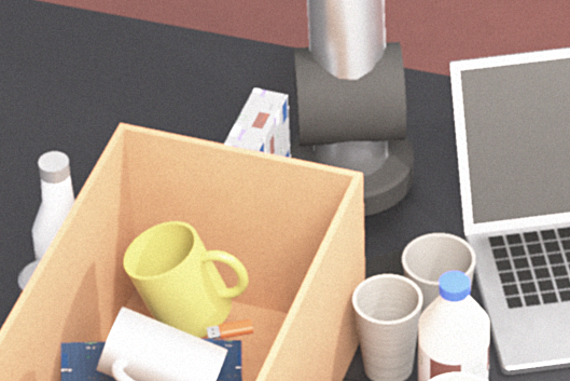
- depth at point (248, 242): 2.91 m.
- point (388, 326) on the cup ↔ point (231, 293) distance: 0.16 m.
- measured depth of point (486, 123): 3.01 m.
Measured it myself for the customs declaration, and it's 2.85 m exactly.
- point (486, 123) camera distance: 2.85 m.
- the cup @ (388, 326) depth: 2.67 m.
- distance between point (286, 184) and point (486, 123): 0.27 m.
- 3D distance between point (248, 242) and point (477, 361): 0.28 m.
